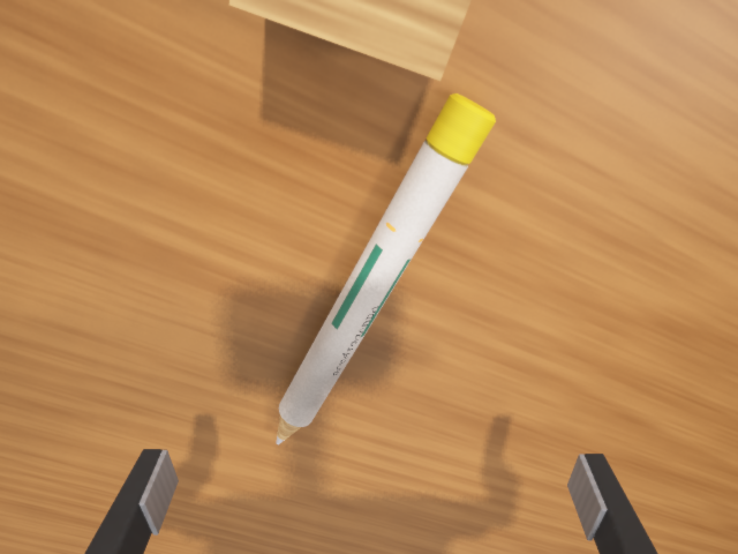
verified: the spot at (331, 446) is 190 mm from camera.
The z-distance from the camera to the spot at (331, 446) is 190 mm.
